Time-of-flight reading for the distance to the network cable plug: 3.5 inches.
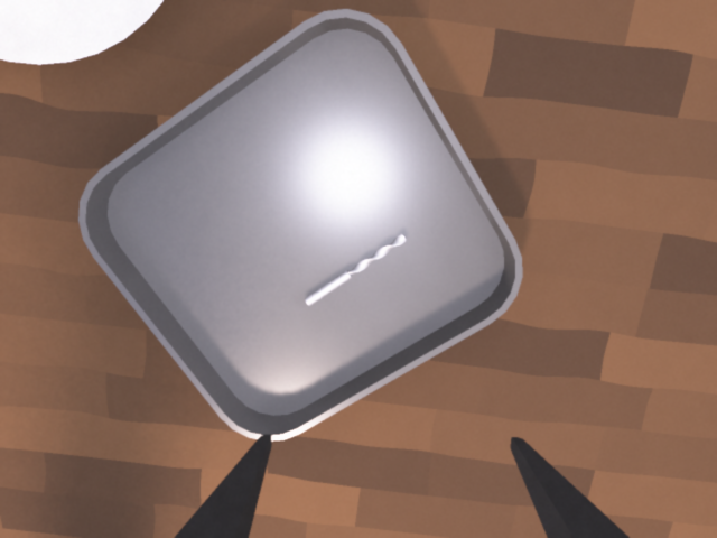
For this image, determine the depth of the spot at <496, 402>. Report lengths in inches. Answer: 14.5
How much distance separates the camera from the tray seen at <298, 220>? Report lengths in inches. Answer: 13.2
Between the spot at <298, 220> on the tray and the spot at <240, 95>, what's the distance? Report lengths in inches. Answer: 3.5
